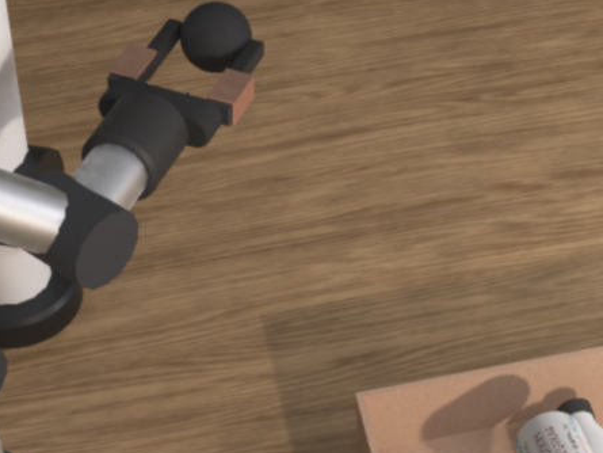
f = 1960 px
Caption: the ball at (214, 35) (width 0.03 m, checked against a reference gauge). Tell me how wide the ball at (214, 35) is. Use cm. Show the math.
Physical size ≈ 3.0 cm (as stated)
So the width is 3.0 cm.
